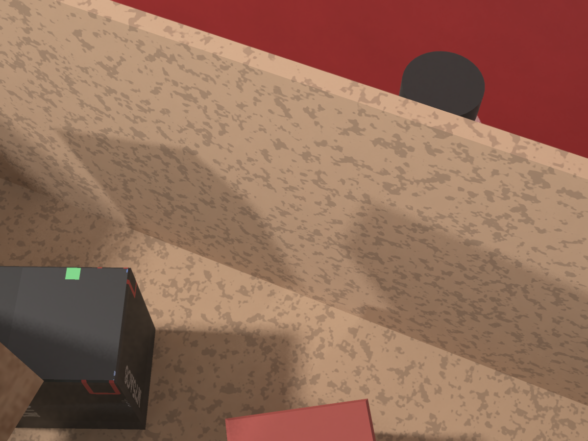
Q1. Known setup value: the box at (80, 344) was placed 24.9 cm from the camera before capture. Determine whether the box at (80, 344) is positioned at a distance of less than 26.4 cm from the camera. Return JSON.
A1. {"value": true}

